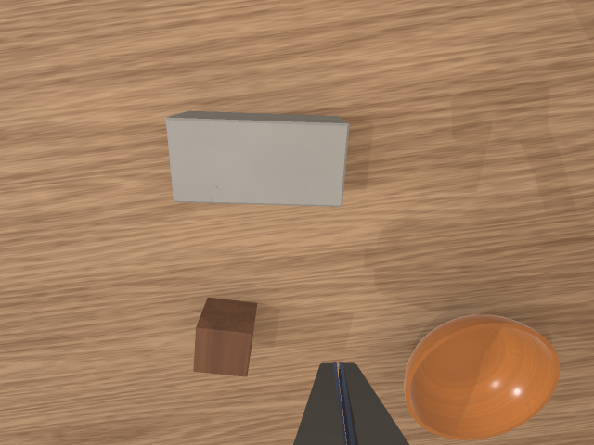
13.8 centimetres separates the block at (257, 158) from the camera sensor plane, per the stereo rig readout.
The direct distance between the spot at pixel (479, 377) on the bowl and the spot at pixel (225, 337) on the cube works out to 16.1 centimetres.
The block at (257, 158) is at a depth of 13.8 centimetres.
